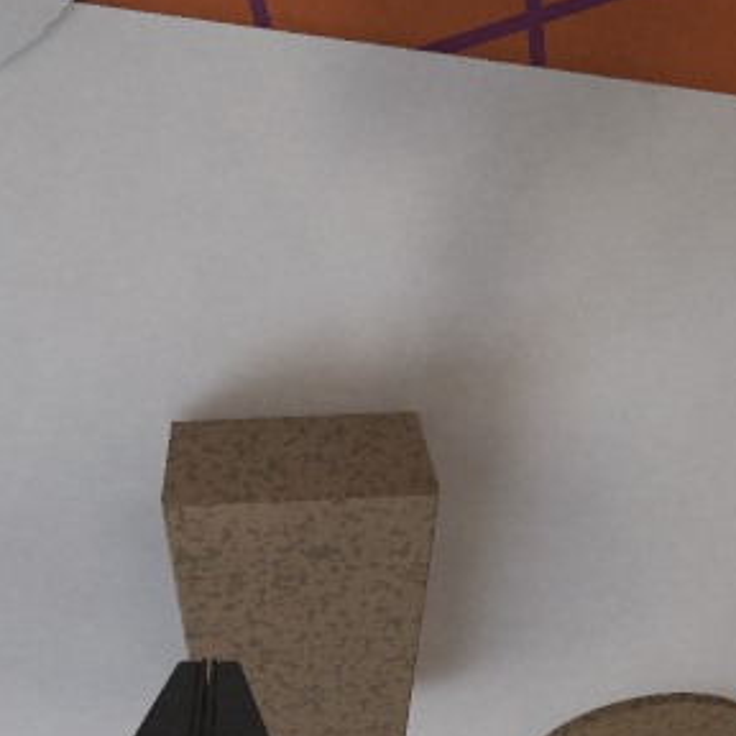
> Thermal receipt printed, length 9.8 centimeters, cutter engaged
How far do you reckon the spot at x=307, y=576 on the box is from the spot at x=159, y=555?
5.4 centimeters
